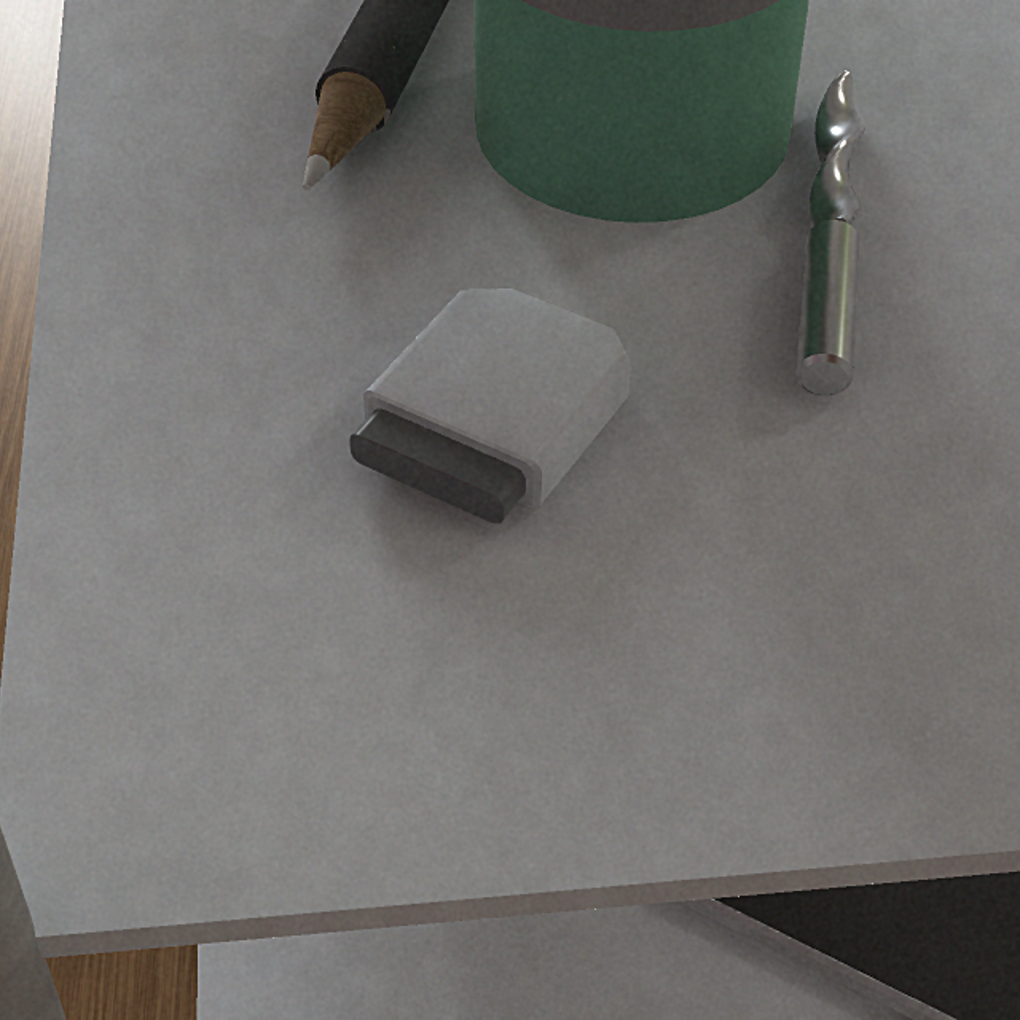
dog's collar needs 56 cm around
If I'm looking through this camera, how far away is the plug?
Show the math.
True span ~ 3.4 cm
Edges: (398, 356), (590, 443)
Span in the image = sqrt((590 - 398)**2 + (443 - 356)**2) = 211 px
Focal length ~ 1910 px
Depth = focal length * true span / span in the image = 1910 * 3.4 / 211 = 30.8 cm
